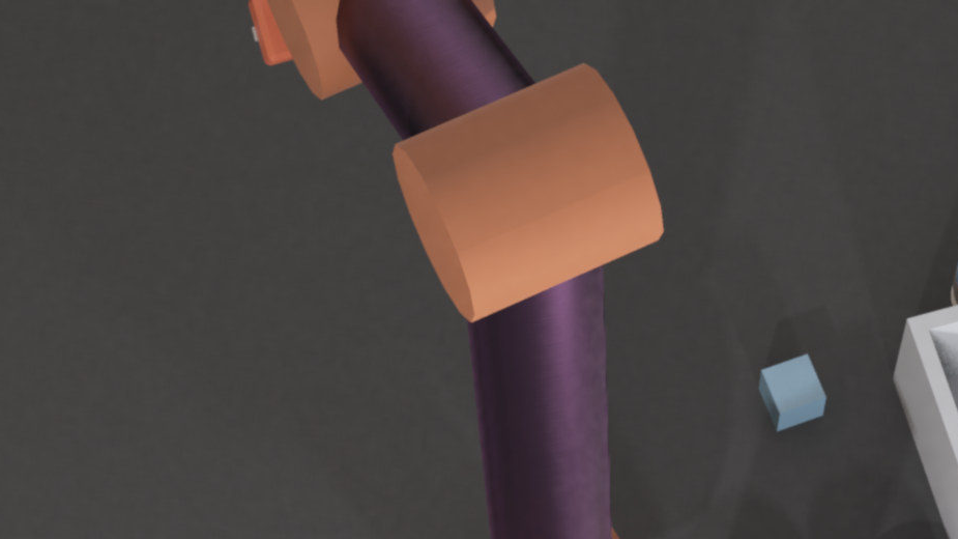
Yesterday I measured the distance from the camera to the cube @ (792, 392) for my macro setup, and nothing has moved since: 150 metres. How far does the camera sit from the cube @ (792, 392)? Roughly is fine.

That 150 metres doesn't fit this picture. I'd estimate 2.8 metres.

